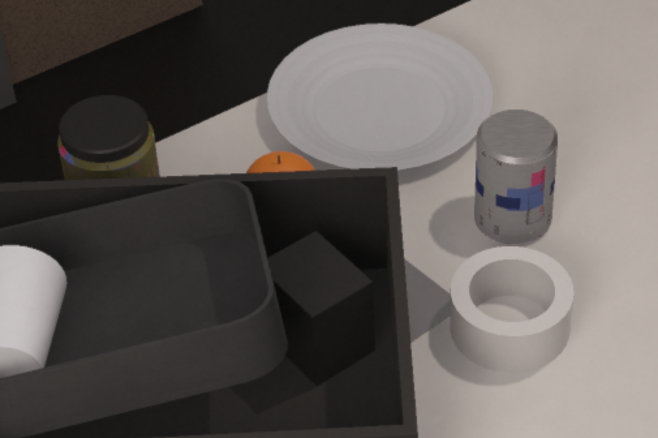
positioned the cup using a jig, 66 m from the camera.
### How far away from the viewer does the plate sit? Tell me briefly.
The depth is 1.79 m.

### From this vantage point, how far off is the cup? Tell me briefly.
66 m can't be right. It looks like about 1.37 m.

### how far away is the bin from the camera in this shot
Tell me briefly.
It's about 1.47 m away.

